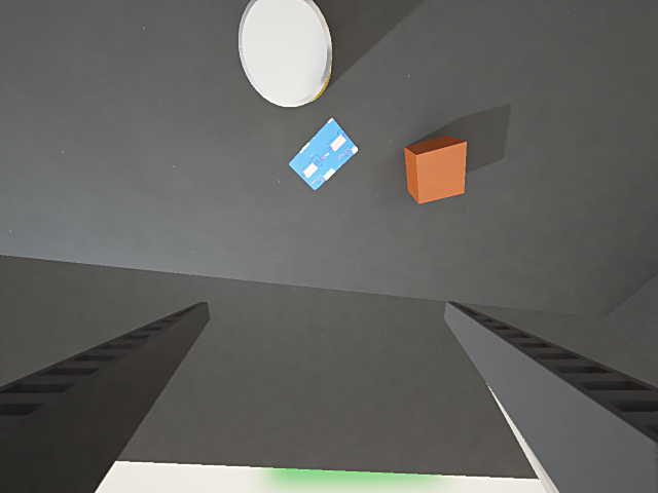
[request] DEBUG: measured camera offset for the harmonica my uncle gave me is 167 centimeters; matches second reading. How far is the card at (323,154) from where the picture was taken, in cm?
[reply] 32.6 centimetres.
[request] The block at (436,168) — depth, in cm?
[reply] 28.7 centimetres.
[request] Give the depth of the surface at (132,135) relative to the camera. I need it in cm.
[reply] 31.3 centimetres.
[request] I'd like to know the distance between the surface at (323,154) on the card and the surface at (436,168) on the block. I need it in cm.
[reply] 15.1 centimetres.
